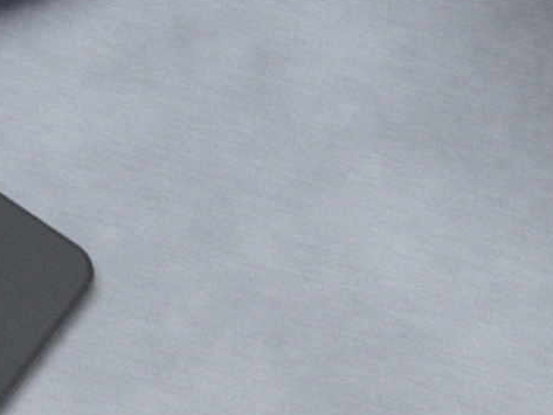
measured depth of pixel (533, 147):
0.394m
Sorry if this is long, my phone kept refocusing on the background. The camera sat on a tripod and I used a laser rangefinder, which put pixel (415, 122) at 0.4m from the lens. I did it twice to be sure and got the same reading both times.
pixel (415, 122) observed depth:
0.4m
